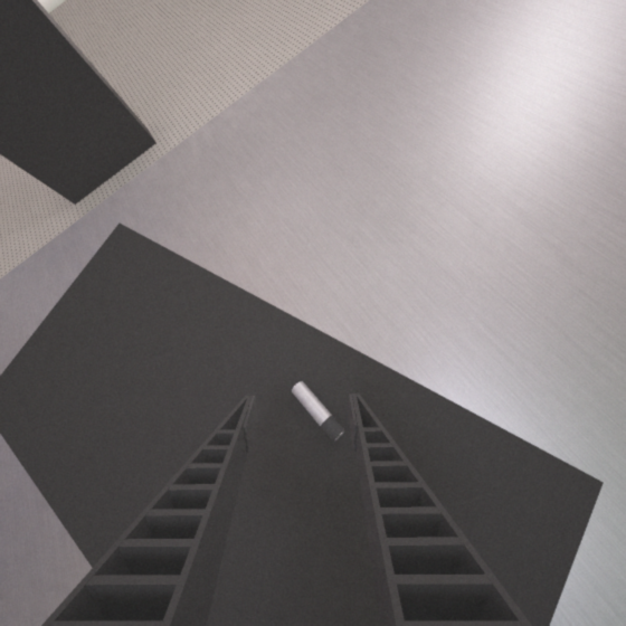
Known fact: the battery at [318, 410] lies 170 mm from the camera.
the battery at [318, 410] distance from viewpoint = 170 mm
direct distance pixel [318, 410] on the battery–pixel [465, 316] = 103 mm
